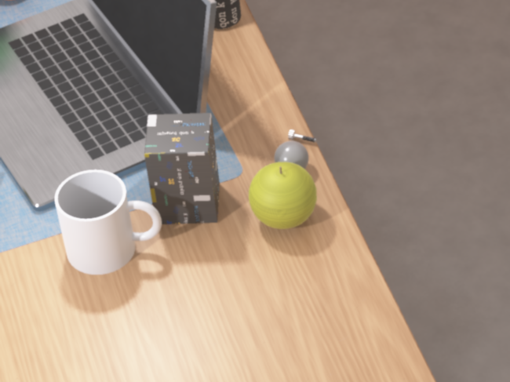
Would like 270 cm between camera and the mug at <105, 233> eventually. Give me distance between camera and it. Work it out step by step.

Actual span ≈ 11.9 cm
Edges: (62, 182), (132, 256)
Span in the image = √((132 - 62)² + (256 - 182)²) = 102 px
Focal length ≈ 1700 px
Depth = focal length × actual span / span in the image = 1700 × 11.9 / 102 = 198.3 cm
